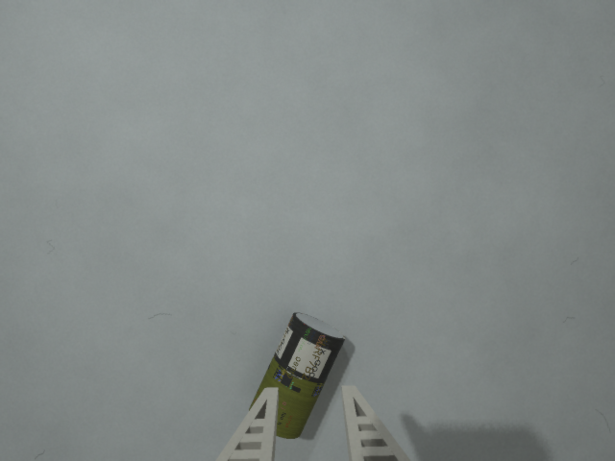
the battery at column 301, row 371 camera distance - 239 mm.
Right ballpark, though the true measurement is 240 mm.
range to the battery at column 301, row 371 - 240 mm.
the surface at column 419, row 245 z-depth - 280 mm.
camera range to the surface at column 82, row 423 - 255 mm.
